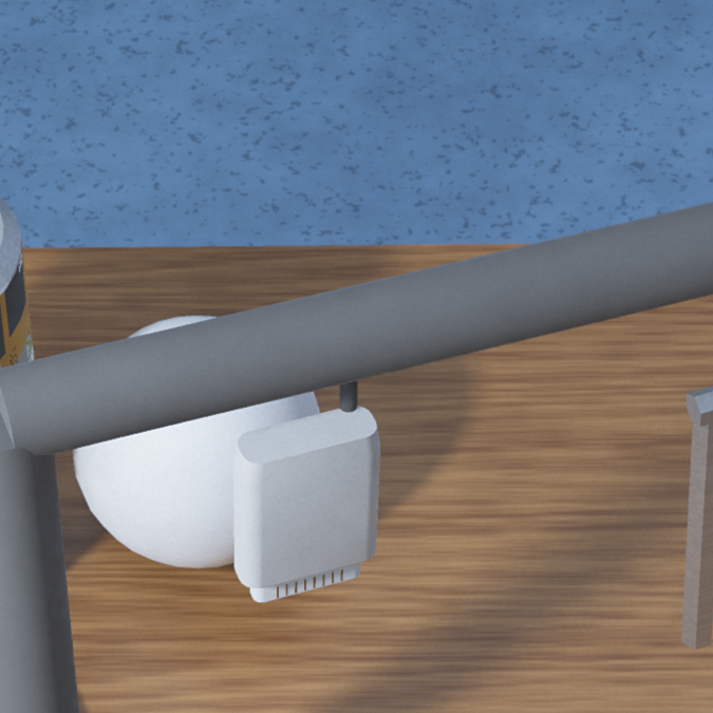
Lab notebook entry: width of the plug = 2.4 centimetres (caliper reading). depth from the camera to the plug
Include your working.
Actual size: about 2.4 cm (given)
Opposite edges: (233, 504), (377, 504)
Size in pixels = 377 - 233 = 144 px
Focal length: about 2460 px
Distance from the camera = focal length * actual size / size in pixels = 2460 * 2.4 / 144 = 41.0 cm
